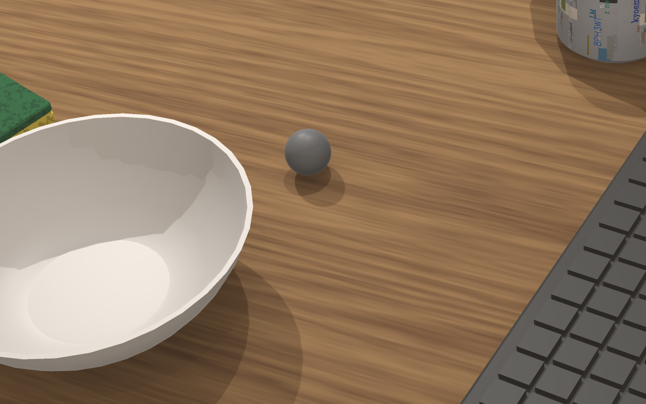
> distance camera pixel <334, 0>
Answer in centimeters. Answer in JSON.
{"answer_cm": 93}
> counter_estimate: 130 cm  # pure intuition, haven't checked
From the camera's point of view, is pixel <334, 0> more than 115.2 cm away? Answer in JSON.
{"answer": false}
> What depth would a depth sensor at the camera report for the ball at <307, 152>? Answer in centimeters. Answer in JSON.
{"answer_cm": 78.2}
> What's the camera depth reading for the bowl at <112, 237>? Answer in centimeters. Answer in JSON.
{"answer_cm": 77.5}
